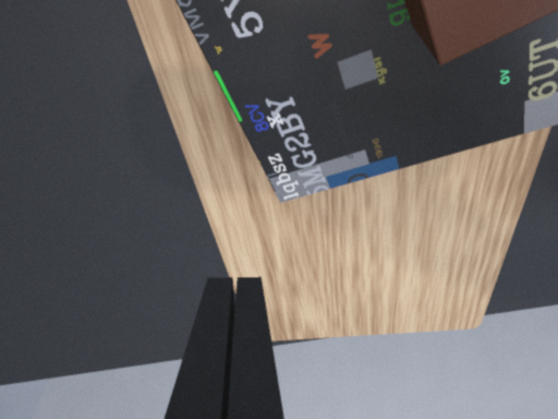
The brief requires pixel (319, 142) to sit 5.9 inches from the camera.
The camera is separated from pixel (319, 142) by 7.2 inches.
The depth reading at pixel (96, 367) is 16.1 inches.
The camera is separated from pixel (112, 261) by 11.6 inches.
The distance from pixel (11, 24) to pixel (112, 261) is 6.6 inches.
